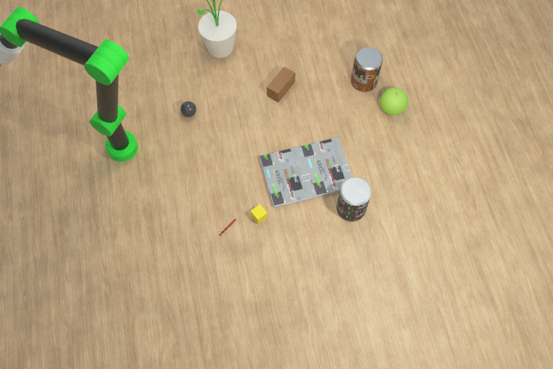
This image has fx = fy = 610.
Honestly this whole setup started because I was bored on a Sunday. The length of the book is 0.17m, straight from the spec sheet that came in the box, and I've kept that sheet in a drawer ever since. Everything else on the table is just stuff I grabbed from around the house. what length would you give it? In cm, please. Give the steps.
True size ≈ 17.0 cm (as stated)
So the length is 17.0 cm.
